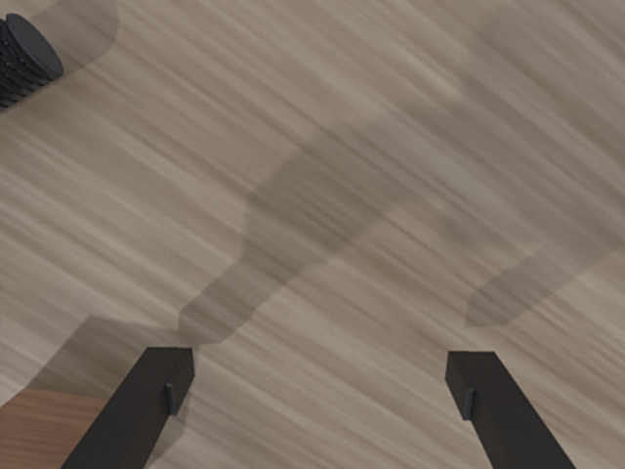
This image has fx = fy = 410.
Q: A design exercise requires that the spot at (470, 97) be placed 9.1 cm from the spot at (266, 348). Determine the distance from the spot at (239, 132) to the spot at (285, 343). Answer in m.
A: 0.063
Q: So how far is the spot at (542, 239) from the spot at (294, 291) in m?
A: 0.077
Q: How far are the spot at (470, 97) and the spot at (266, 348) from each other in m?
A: 0.095
